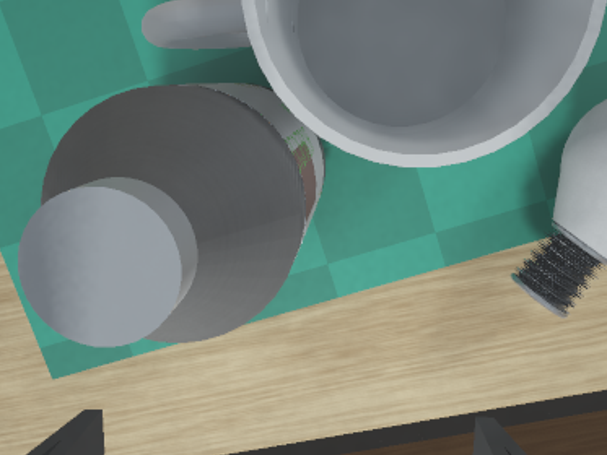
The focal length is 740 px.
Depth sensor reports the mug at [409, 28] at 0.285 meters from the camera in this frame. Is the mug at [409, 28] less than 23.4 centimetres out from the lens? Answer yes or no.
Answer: No.
